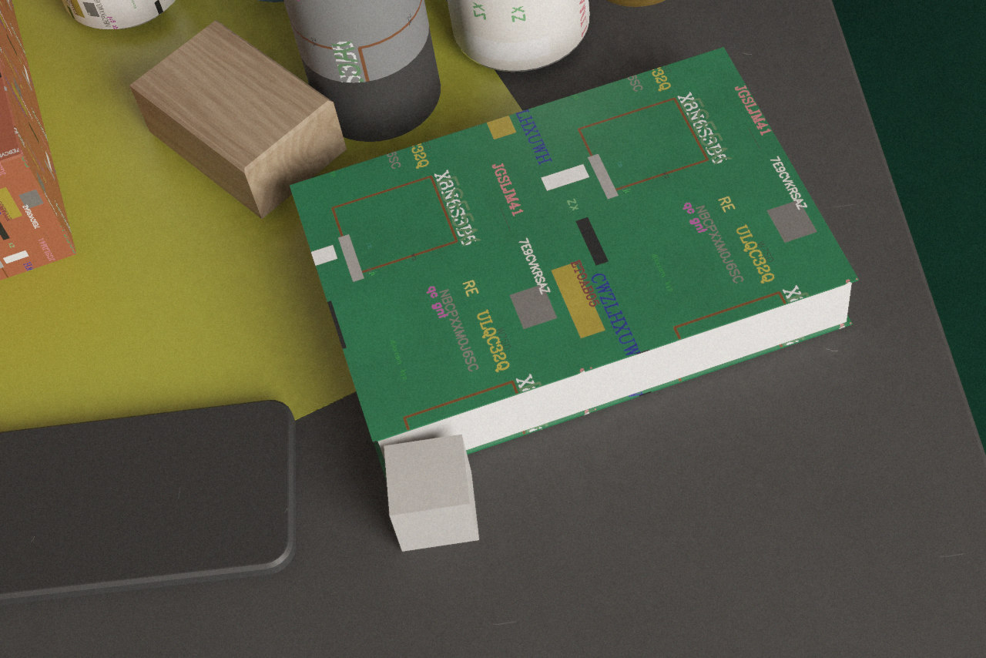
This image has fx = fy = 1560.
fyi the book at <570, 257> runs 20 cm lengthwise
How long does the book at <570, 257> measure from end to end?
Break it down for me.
Actual span ~ 20.0 cm (given)
There's nothing to calculate: the length is 20.0 cm.
